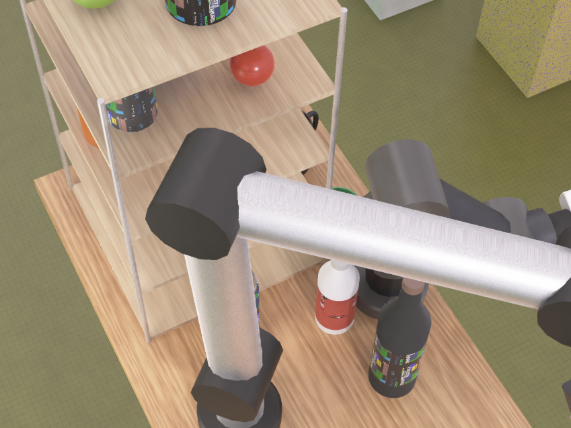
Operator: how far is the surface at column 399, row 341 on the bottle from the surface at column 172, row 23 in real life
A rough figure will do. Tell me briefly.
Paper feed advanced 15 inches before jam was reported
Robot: It's about 22 inches.
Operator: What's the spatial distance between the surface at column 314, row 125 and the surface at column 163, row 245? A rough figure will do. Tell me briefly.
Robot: About 16 inches.
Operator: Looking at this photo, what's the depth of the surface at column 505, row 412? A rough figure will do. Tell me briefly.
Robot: Close to 65 inches.
